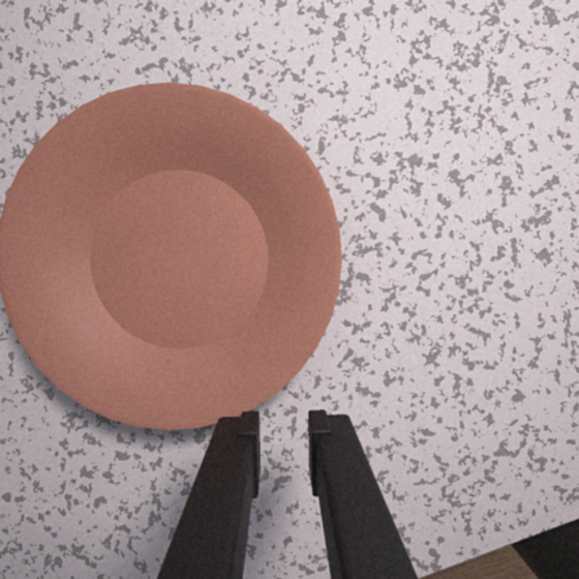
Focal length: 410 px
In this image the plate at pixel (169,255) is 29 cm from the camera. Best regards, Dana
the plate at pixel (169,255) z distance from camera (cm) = 29
